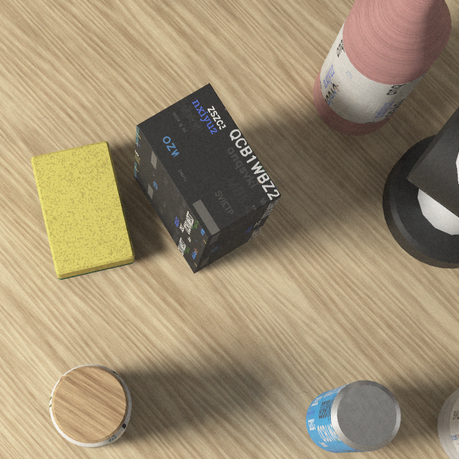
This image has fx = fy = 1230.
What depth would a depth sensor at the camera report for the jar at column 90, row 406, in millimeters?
Roughly 914 millimetres.

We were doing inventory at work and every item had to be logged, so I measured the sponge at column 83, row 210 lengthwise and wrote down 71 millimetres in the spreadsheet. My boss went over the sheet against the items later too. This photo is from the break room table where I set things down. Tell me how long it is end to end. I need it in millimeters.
71 millimetres.

